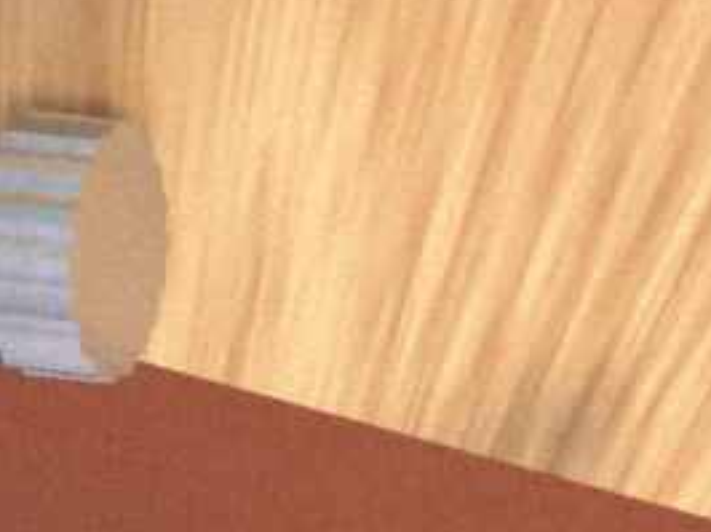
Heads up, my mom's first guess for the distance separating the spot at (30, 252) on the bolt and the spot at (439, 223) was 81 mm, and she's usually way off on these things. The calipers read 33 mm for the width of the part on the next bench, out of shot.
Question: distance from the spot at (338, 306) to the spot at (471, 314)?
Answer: About 23 mm.

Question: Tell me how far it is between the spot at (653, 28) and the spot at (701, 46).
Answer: About 7 mm.

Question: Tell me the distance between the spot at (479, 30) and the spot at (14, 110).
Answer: About 74 mm.

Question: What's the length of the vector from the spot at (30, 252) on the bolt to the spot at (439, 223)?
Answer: About 62 mm.

